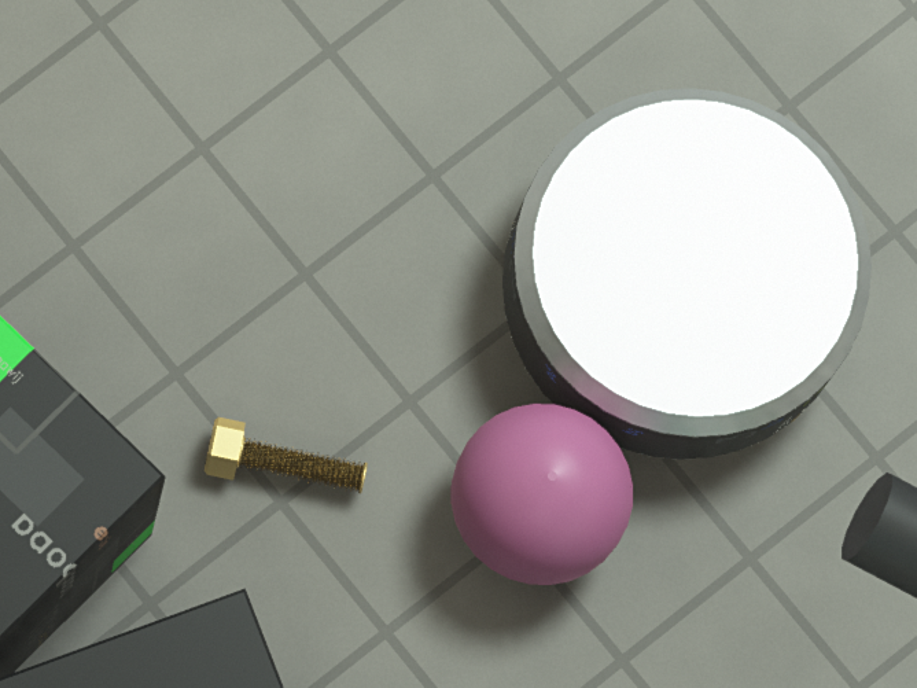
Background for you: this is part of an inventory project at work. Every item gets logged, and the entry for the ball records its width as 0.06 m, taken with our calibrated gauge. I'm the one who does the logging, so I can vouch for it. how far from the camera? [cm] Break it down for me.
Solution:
Physical size ≈ 6.0 cm (given)
Edges: (452, 494), (632, 494)
Apparent size = 632 − 452 = 180 px
Focal length ≈ 5570 px
Distance from the camera = focal length × physical size ÷ apparent size = 5570 × 6.0 ÷ 180 = 185.7 cm
